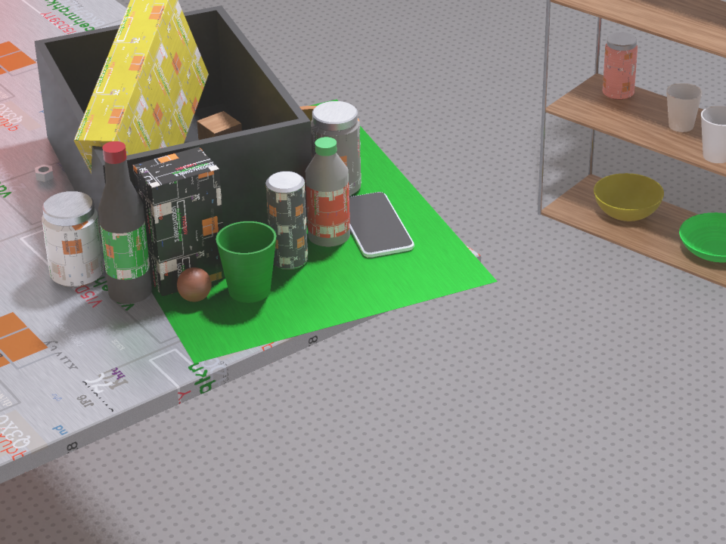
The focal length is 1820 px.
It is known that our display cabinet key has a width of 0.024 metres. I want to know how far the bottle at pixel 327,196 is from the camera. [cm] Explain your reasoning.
Actual size ≈ 6.0 cm
Edge pixels: (306, 192), (349, 191)
Size in pixels = √((349 − 306)² + (192 − 191)²) = 43 px
Distance = focal length × actual size / size in pixels = 1820 × 6.0 / 43 = 254.0 cm
